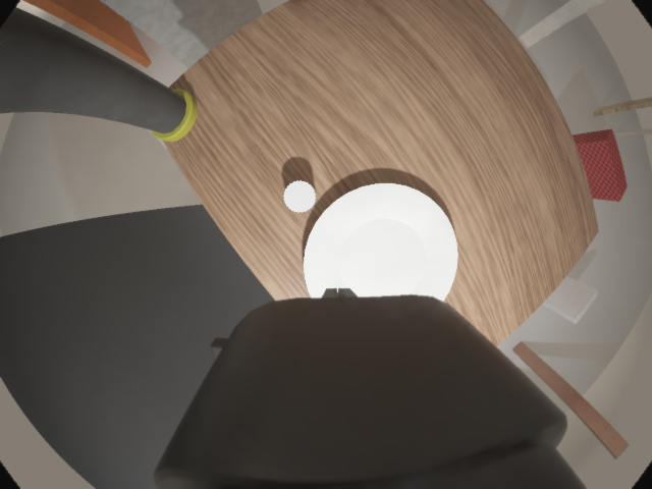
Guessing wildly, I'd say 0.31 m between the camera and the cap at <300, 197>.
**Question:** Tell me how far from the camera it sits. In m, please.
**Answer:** 0.314 m

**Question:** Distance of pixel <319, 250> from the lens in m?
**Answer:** 0.341 m

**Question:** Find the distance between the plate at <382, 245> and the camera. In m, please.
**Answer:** 0.348 m

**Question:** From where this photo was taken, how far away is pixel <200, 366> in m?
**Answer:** 0.509 m

